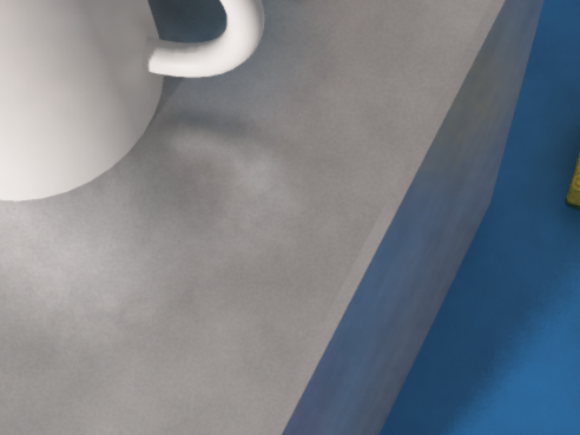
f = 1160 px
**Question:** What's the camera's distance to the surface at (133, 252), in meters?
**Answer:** 0.34 metres.

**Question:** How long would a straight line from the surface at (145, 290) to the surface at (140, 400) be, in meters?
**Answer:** 0.031 metres.

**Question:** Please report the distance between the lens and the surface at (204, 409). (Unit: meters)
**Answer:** 0.322 metres.

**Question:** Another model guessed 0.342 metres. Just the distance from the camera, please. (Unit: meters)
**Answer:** 0.322 metres.

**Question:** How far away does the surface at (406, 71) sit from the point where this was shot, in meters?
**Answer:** 0.356 metres.

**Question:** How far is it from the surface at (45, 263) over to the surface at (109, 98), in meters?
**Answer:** 0.054 metres.

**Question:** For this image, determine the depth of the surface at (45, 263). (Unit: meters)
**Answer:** 0.34 metres.

